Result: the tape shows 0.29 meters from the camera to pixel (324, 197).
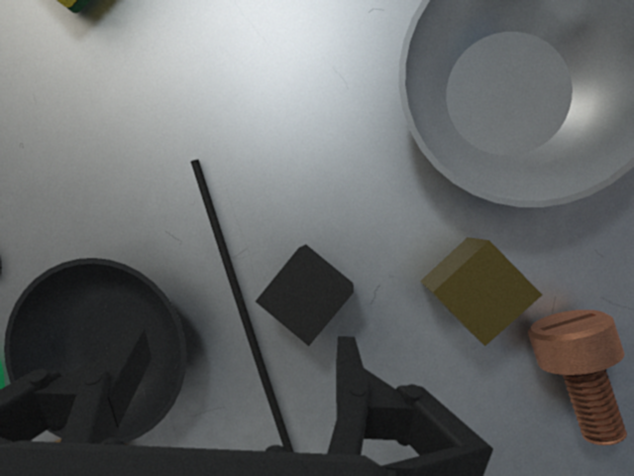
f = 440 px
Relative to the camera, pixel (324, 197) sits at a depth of 0.29 meters.
